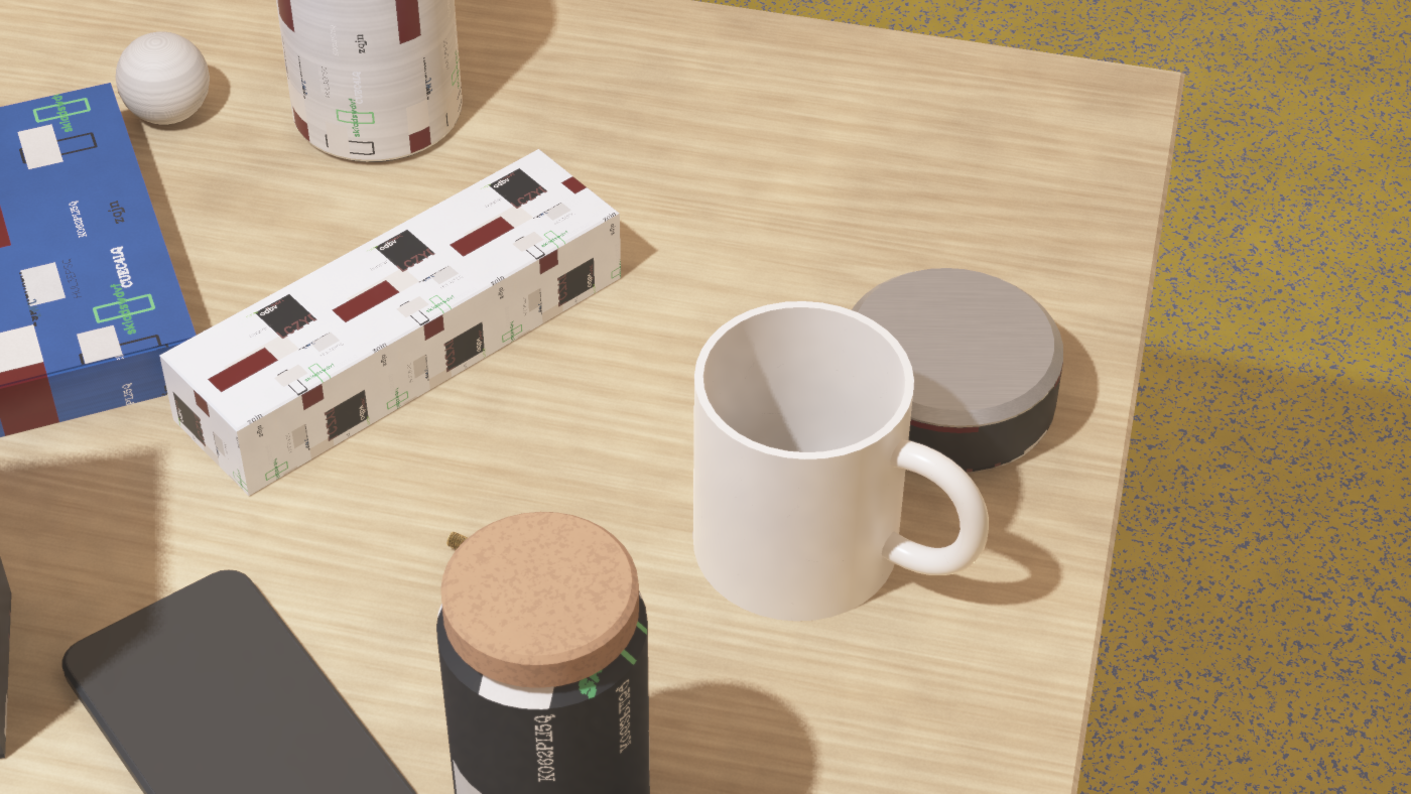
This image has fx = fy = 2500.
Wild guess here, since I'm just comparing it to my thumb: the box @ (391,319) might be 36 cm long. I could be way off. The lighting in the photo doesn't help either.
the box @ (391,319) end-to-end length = 18.7 cm.
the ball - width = 3.9 cm.
